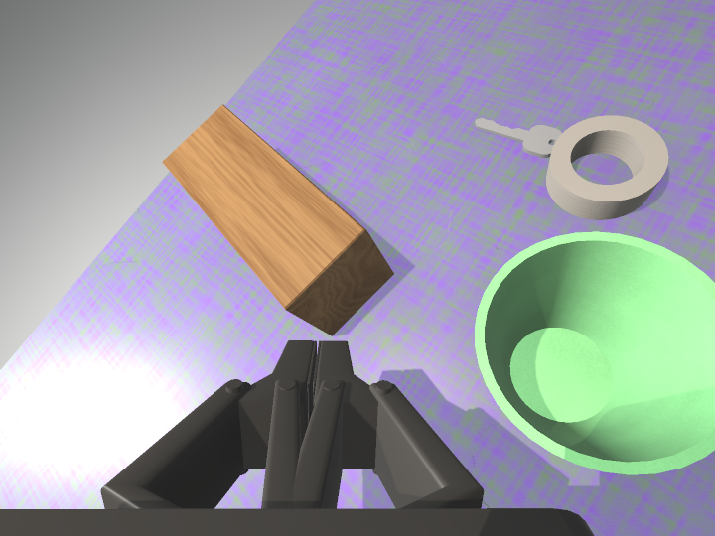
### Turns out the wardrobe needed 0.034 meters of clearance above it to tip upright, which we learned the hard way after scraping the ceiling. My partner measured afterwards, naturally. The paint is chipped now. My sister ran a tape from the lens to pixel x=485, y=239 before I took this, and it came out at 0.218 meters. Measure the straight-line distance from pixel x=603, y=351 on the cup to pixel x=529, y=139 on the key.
0.124 meters

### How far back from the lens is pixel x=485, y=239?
0.218 meters

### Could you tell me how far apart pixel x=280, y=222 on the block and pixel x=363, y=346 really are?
0.081 meters

